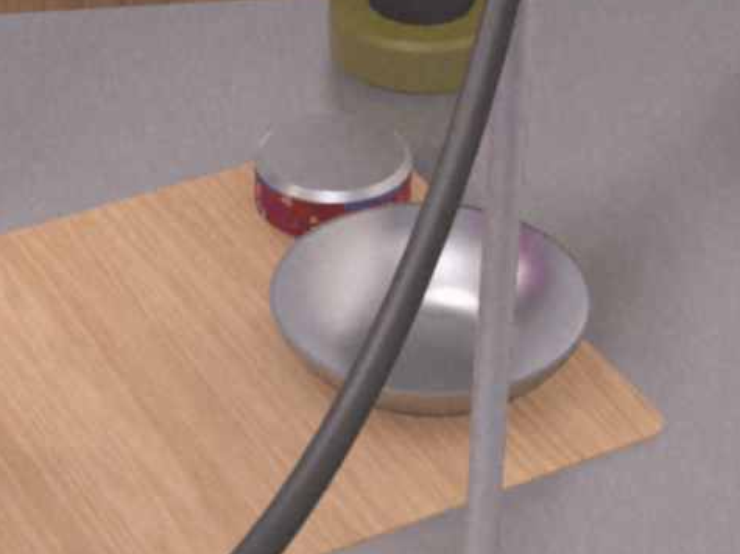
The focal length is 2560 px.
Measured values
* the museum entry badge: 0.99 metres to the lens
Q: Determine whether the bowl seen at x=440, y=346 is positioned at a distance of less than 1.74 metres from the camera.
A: Yep.
